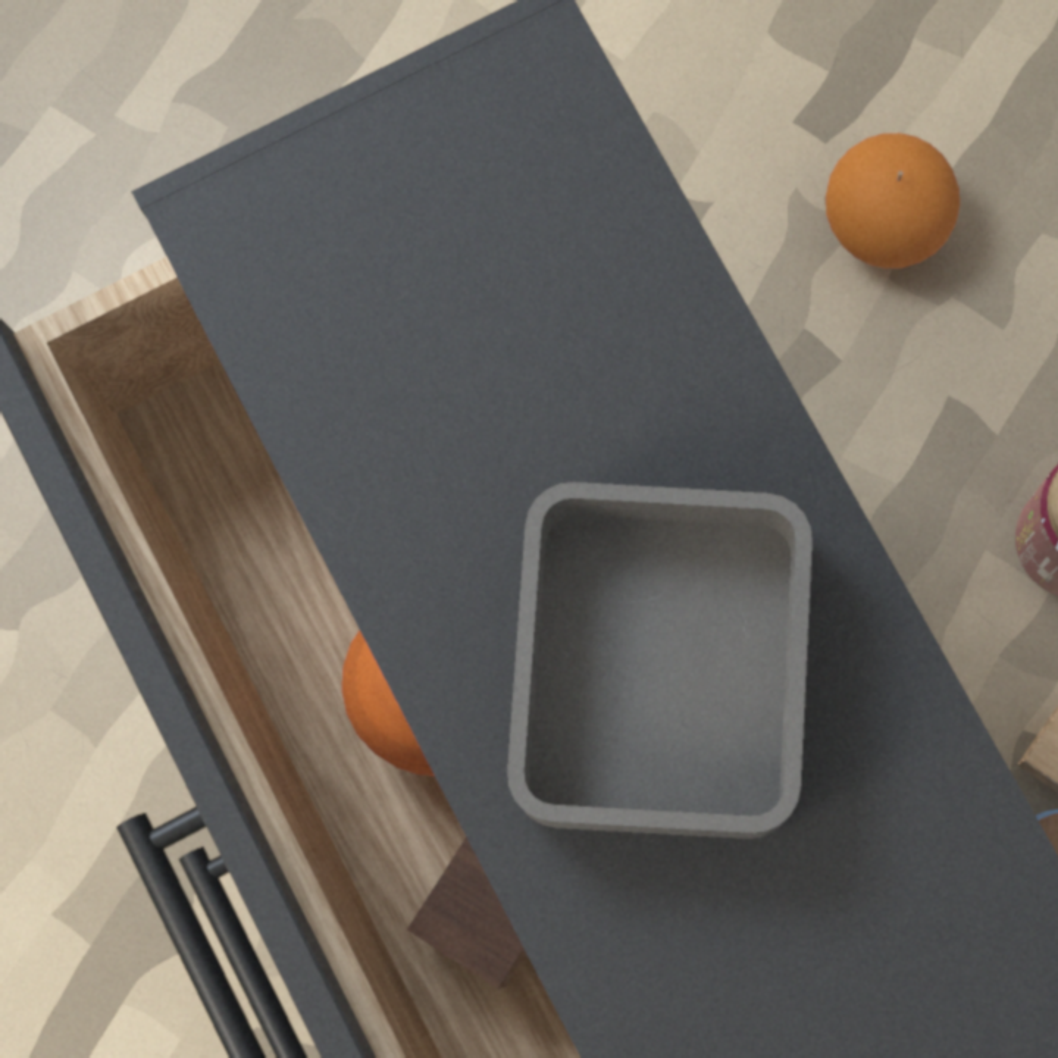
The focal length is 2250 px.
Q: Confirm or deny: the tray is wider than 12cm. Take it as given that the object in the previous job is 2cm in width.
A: No.
